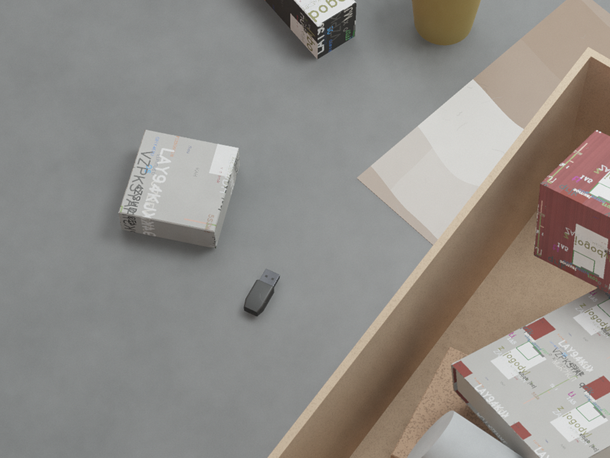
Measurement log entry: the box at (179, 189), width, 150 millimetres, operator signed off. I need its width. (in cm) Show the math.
True size: about 15.0 cm (as stated)
No estimate is needed, so the answer is 15.0 cm.
